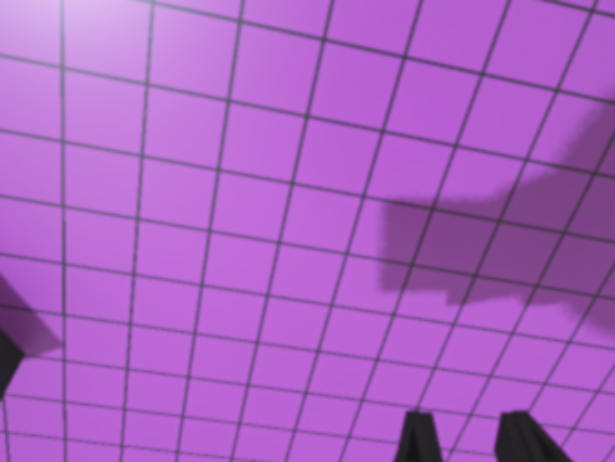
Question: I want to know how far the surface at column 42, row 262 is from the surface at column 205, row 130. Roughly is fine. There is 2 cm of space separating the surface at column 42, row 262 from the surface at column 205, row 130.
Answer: 2 cm

